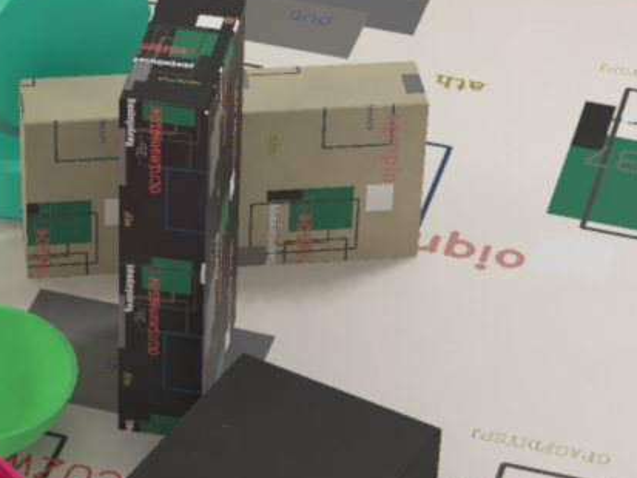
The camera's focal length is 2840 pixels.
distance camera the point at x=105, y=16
approximately 1335 millimetres
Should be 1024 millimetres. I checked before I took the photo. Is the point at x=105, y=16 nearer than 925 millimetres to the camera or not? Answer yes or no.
no
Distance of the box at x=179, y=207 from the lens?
approximately 907 millimetres
